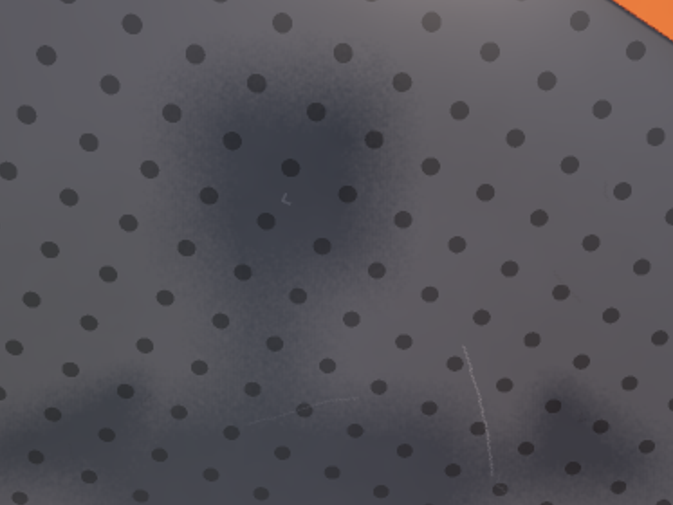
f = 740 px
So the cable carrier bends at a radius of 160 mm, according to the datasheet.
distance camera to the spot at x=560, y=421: 200 mm
